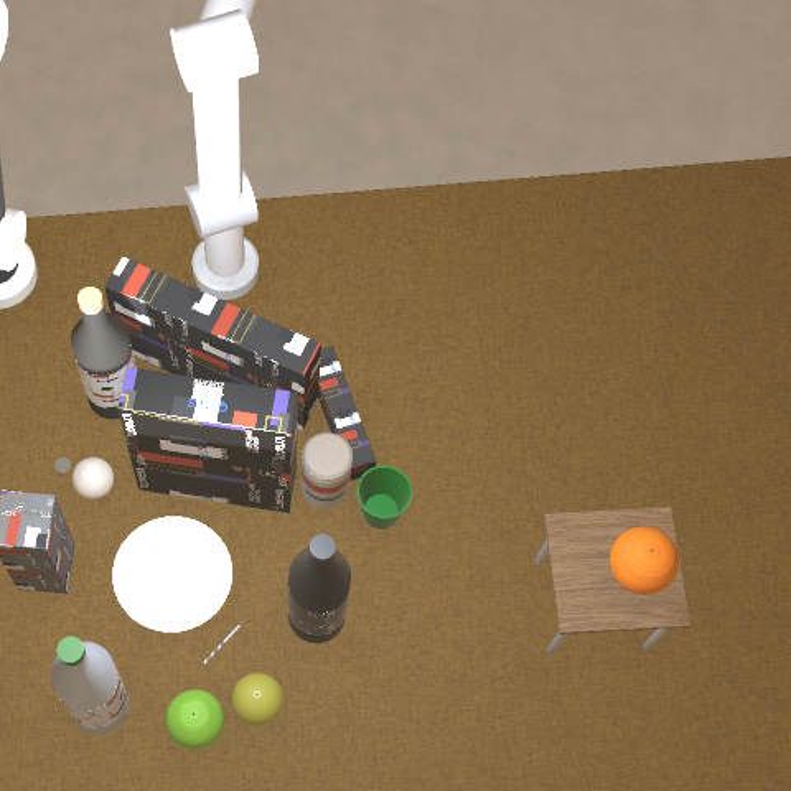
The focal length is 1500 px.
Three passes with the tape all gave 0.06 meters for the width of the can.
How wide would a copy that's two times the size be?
0.12 meters
